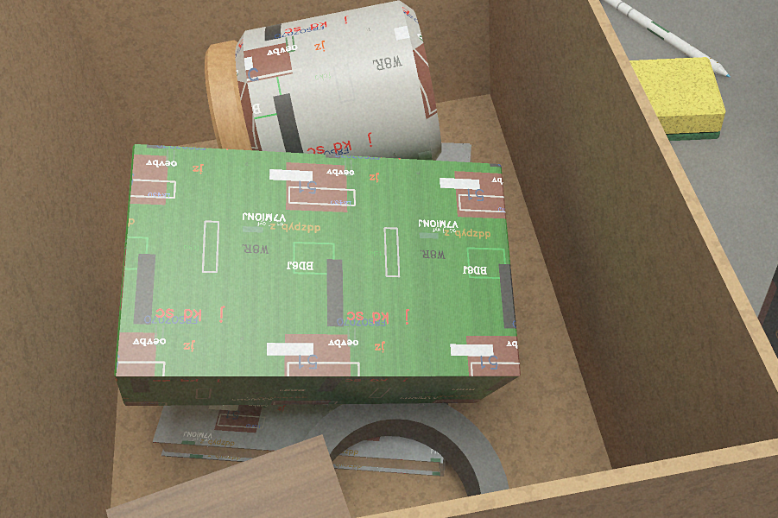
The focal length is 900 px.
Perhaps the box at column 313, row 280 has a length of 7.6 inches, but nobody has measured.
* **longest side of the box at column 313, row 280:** 6.4 inches
